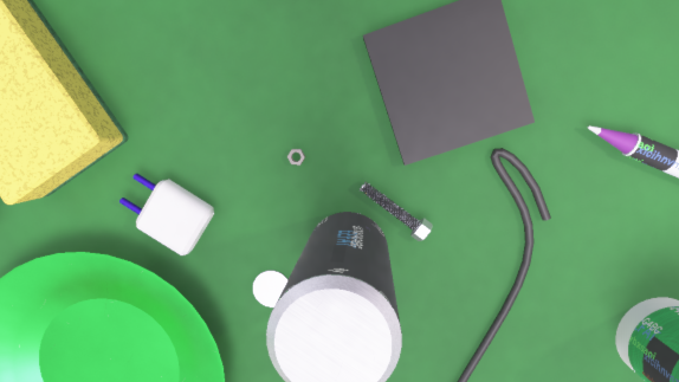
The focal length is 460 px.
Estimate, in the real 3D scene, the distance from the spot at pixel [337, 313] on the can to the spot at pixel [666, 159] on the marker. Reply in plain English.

The distance is about 22.9 centimetres.

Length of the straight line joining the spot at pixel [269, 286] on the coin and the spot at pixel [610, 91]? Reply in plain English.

About 25.1 centimetres, straight-line.

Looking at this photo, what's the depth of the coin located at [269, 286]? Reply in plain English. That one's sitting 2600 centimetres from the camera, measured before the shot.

I think there's been a mix-up: it looks like 31.2 centimetres, not 2600 centimetres.

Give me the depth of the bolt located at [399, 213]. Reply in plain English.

The bolt located at [399, 213] sits about 29.3 centimetres away.

